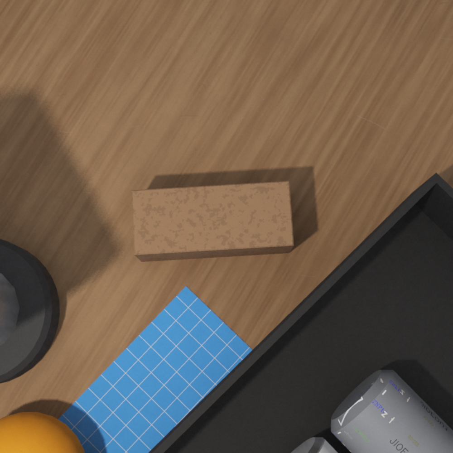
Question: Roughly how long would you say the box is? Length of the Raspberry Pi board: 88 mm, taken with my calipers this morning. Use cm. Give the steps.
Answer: Depth ≈ 56.8 cm
Edge pixels: (133, 226), (291, 216)
Apparent size = √((291 − 133)² + (226 − 216)²) = 158 px
Focal length ≈ 810 px
Physical size = depth × apparent size ÷ focal length = 56.8 × 158 ÷ 810 = 11.1 cm
